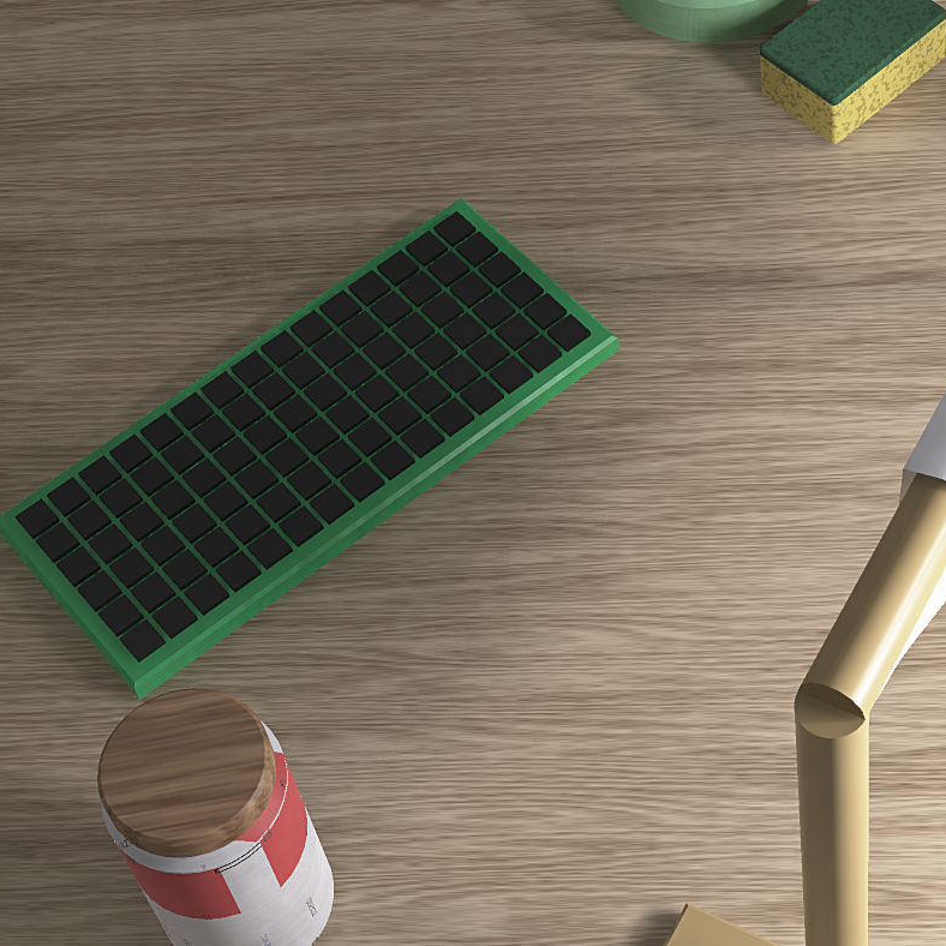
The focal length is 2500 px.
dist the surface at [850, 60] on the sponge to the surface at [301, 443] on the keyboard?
approx 0.36 metres
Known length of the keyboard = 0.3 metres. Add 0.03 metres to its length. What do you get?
That comes to 0.33 metres.
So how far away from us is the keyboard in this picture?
It's 1.25 metres away.
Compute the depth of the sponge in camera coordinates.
That's 1.33 metres.
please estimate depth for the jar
1 metre from the camera.
